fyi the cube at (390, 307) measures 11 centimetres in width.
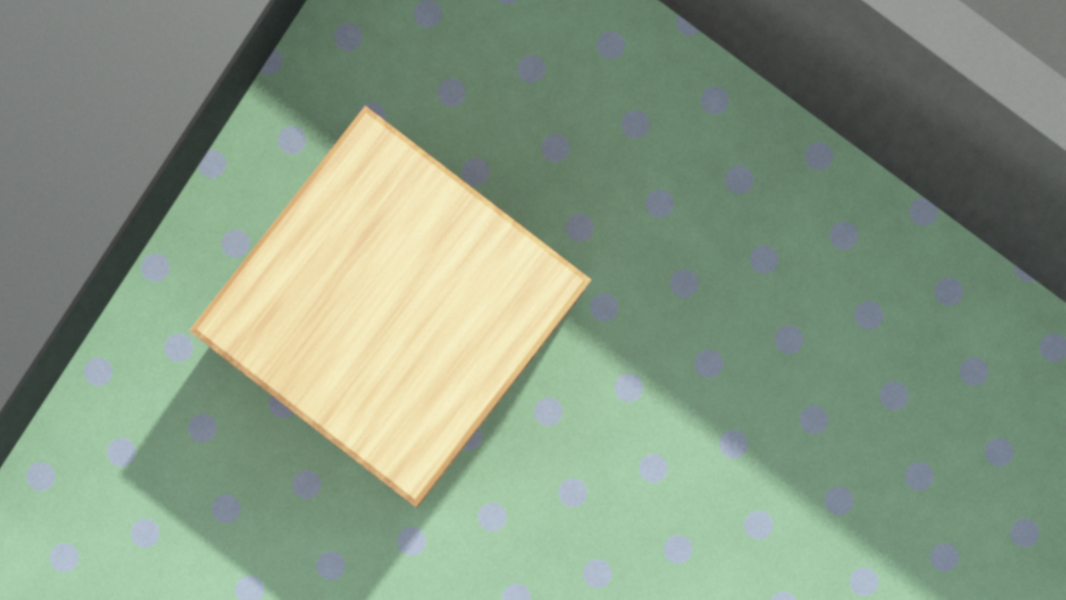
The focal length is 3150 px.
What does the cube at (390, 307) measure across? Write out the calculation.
True size ≈ 11.0 cm, as given
So the width is 11.0 cm.
